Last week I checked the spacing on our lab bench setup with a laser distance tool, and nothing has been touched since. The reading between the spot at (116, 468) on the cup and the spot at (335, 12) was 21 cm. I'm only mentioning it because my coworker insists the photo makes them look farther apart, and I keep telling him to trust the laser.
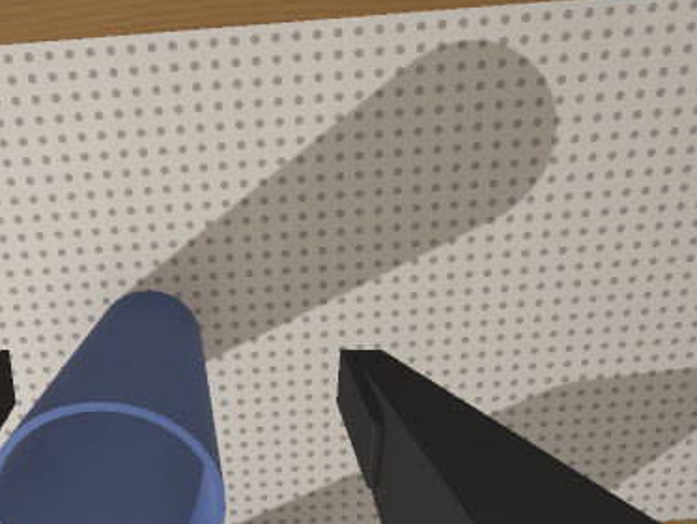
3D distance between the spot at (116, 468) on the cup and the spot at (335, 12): 21 cm
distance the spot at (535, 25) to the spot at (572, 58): 2 cm
